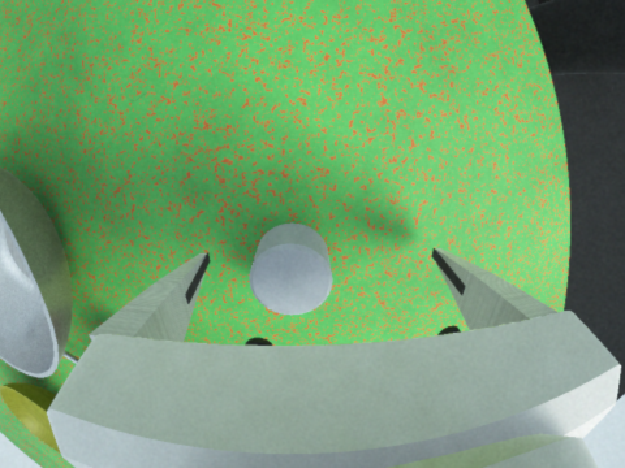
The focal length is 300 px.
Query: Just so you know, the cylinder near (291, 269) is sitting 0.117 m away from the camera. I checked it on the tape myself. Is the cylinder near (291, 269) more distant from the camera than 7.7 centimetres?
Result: yes
